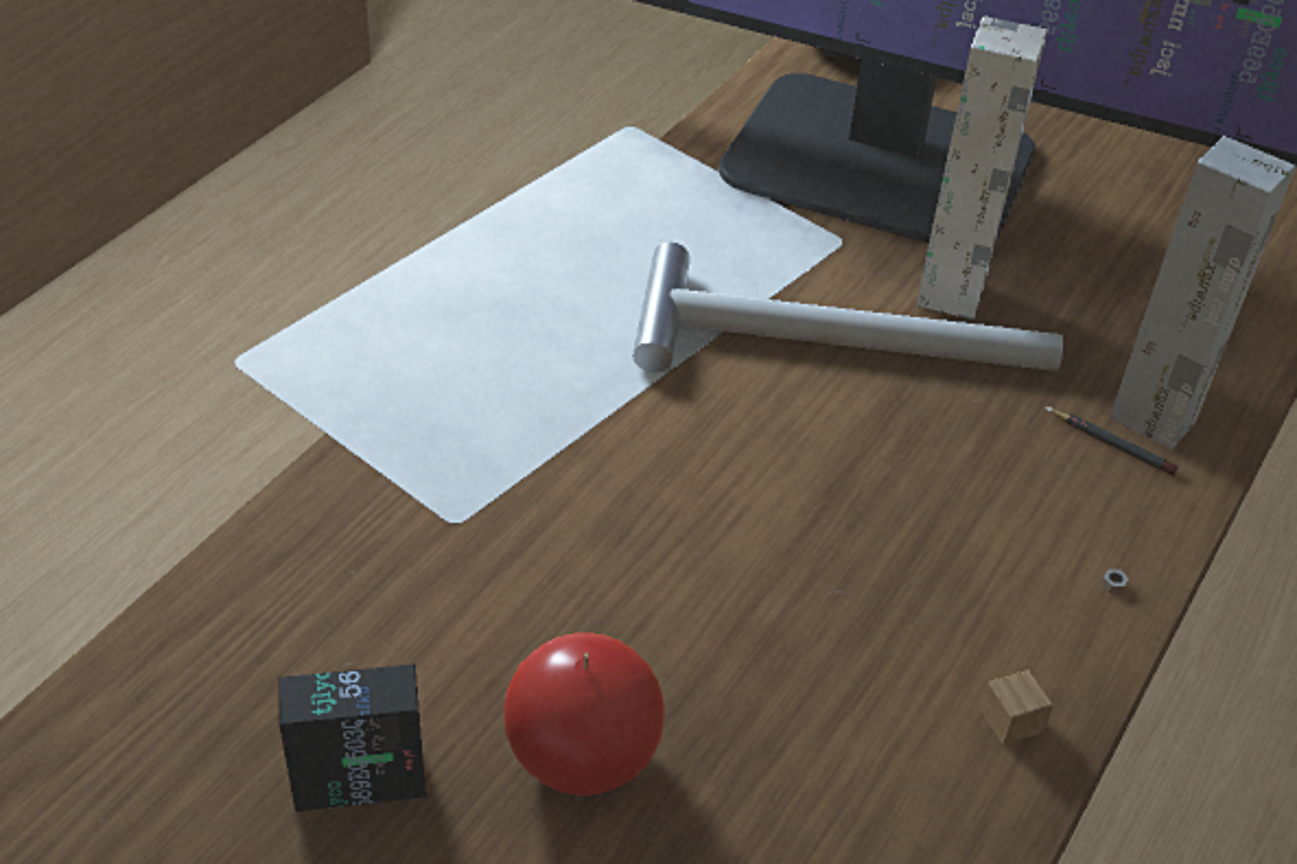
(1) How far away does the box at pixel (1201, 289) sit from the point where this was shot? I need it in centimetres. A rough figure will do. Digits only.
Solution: 99
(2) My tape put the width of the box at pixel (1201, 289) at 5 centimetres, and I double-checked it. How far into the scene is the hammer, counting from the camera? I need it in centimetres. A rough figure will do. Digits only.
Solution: 112
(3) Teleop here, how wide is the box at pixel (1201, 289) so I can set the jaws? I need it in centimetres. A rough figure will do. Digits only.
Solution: 5
